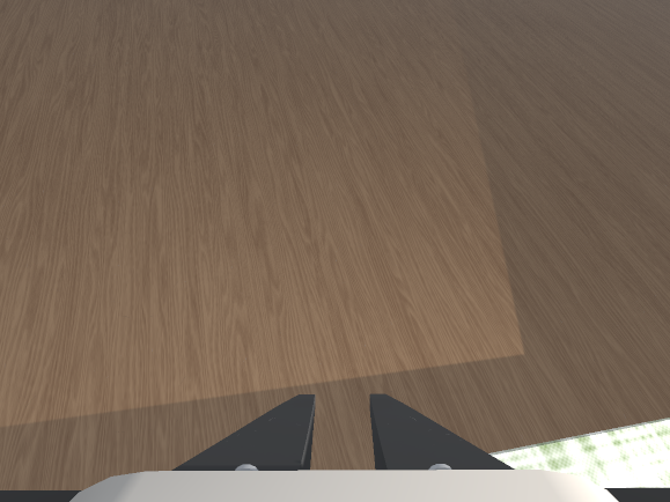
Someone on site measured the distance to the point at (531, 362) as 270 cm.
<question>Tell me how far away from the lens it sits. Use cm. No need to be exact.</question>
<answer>270</answer>
